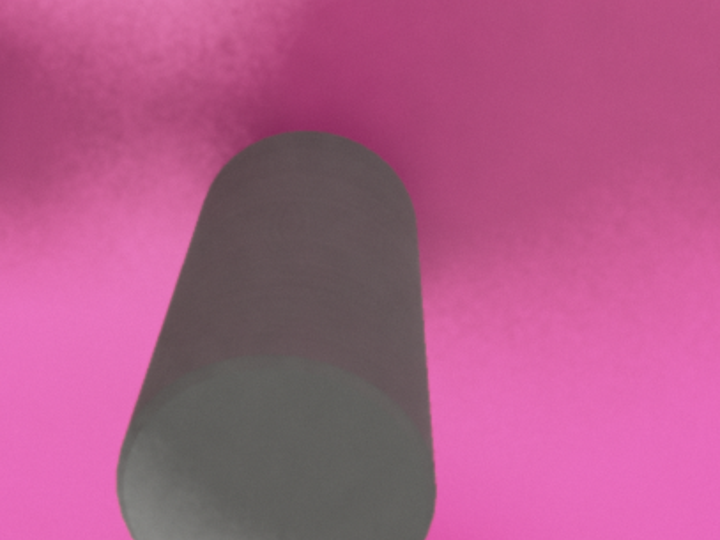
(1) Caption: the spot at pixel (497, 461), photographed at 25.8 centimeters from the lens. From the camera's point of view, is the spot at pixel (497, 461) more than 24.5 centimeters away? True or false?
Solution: true
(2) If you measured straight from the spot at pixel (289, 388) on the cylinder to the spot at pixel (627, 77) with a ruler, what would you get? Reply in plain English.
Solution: A straight line from the spot at pixel (289, 388) on the cylinder to the spot at pixel (627, 77) would be 10.4 centimeters long.
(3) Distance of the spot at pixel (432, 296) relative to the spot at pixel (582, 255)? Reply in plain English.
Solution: A string stretched from the spot at pixel (582, 255) to the spot at pixel (432, 296) would measure 3.1 centimeters.
